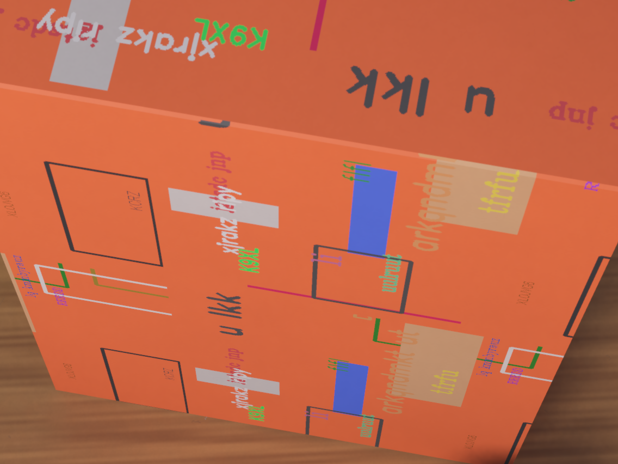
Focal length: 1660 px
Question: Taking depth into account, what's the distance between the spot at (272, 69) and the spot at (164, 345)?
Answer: Between the spot at (272, 69) and the spot at (164, 345), the distance is 15.8 centimetres.

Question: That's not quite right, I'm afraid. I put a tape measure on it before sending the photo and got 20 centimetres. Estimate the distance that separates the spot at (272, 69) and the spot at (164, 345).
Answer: As the crow flies, the spot at (272, 69) to the spot at (164, 345) is 20 centimetres.

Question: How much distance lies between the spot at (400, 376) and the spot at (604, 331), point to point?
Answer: The straight-line distance between the spot at (400, 376) and the spot at (604, 331) is 14.7 centimetres.

